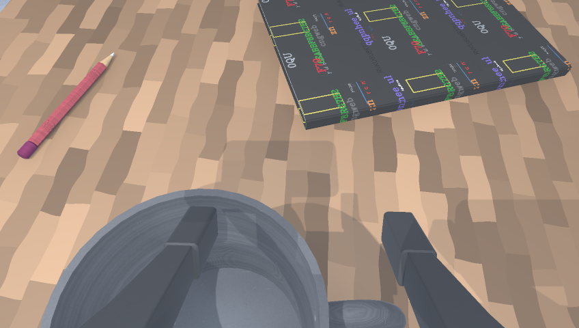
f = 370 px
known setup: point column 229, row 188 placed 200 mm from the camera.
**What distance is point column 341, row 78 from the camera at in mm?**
235 mm.

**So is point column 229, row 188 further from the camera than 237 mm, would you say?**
No.

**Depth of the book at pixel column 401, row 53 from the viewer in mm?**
250 mm.

